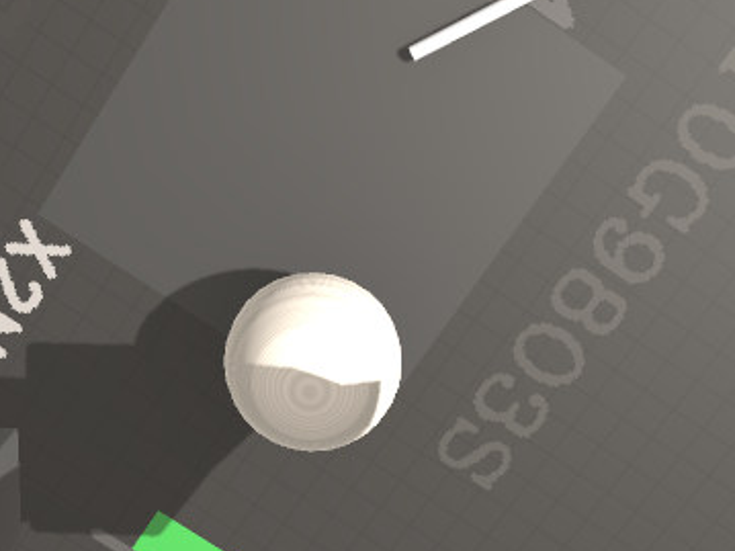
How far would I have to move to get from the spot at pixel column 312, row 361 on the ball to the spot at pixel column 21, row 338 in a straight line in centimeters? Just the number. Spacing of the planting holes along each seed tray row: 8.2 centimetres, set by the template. 8.4
